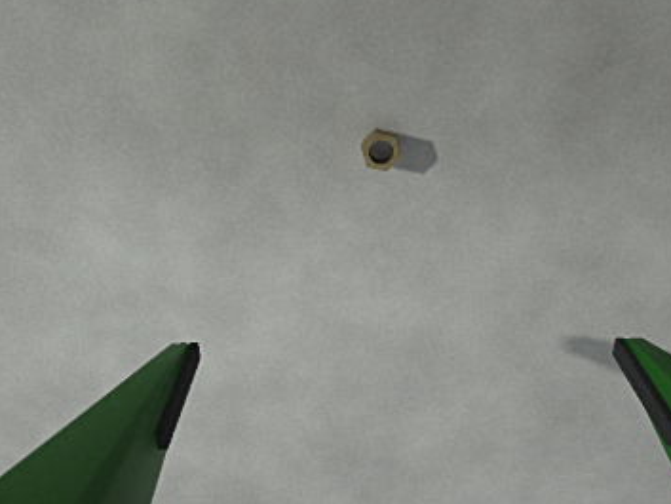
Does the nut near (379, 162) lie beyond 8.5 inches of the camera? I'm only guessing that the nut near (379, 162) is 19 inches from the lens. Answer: Nope
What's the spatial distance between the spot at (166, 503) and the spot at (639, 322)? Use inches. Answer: Looks like 7 inches.
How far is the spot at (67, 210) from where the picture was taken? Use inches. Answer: I'd estimate 7.3 inches.
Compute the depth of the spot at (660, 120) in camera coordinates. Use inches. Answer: Close to 6.6 inches.
